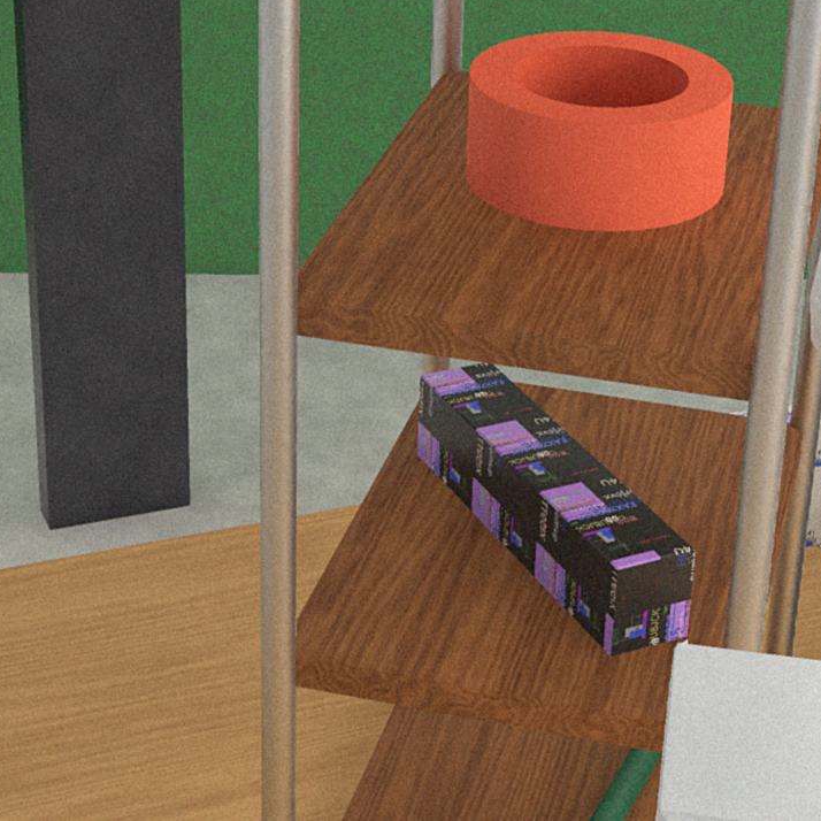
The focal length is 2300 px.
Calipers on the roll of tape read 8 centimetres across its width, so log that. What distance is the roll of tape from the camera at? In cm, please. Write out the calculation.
Physical span = 8.0 cm (as stated)
Edge pixels: (468, 124), (727, 138)
Span in pixels = √((727 − 468)² + (138 − 124)²) = 259 px
Depth = focal length × physical span / span in pixels = 2300 × 8.0 / 259 = 71.0 cm
